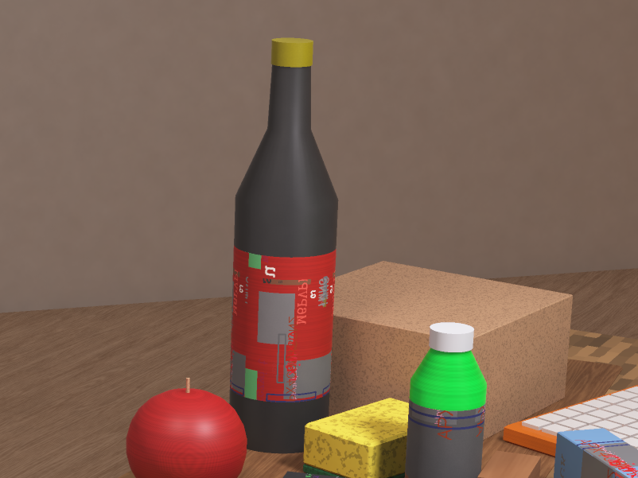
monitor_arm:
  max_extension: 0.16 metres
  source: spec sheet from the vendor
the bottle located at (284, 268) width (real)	0.07 metres
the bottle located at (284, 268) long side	0.3 metres
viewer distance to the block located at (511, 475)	1.36 metres
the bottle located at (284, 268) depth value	1.43 metres
